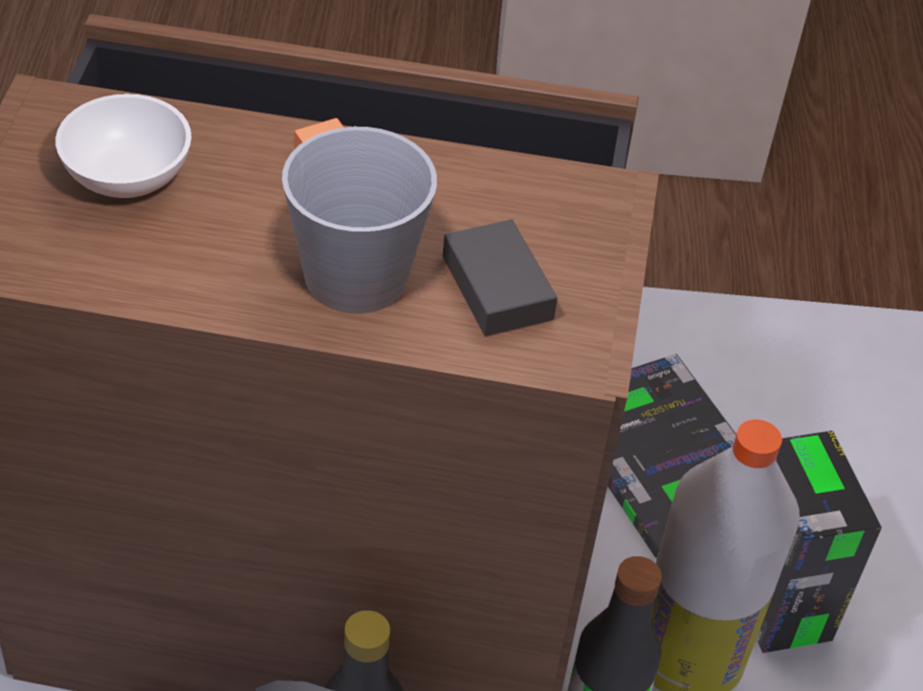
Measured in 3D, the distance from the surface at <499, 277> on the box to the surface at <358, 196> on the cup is 10 cm.
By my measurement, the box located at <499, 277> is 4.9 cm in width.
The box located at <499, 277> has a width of 4.9 cm.
